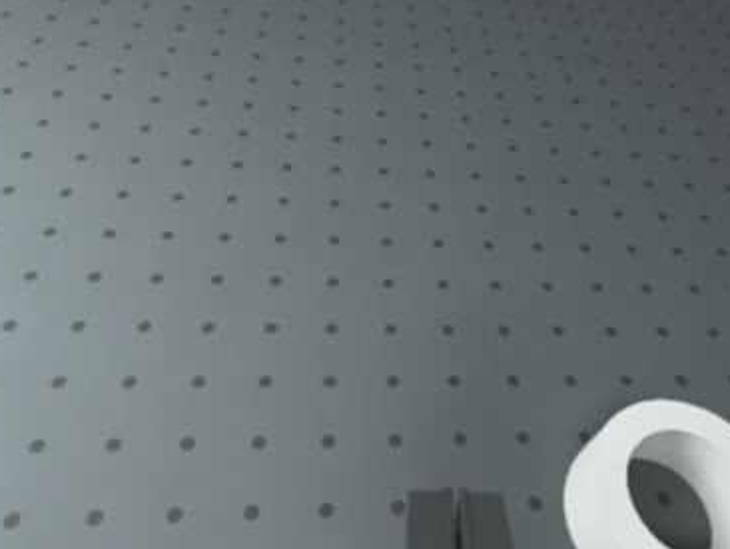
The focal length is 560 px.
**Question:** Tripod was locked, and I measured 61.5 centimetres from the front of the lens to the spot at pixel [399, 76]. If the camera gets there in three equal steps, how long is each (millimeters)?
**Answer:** That comes to 205 mm.

